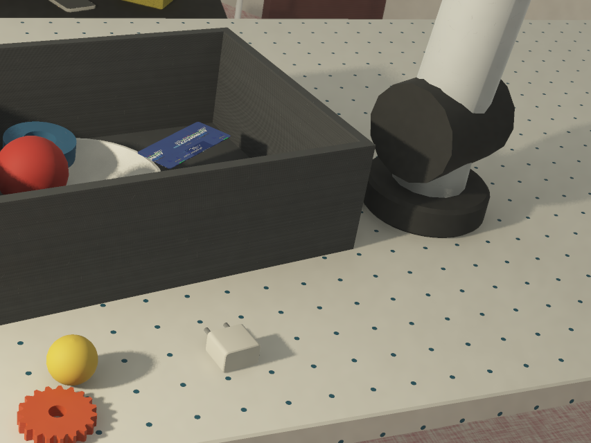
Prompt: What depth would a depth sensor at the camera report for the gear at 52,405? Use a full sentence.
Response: The range from the camera to the gear at 52,405 is 77.1 cm.

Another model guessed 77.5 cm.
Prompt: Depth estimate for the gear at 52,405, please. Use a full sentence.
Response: The range from the camera to the gear at 52,405 is 77.1 cm.

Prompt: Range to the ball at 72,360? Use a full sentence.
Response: The camera is separated from the ball at 72,360 by 78.6 cm.

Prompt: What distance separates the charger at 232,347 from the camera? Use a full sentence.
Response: Relative to the camera, the charger at 232,347 sits at a depth of 84.6 cm.

